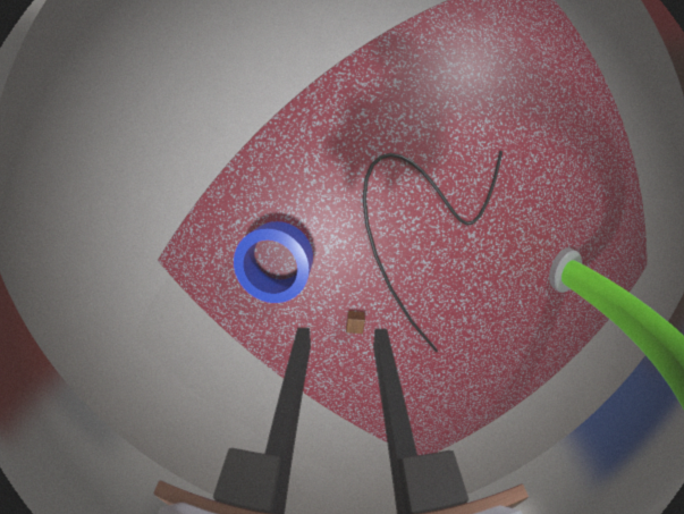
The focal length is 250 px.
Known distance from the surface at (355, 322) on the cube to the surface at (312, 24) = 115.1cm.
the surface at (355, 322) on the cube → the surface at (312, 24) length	115.1cm
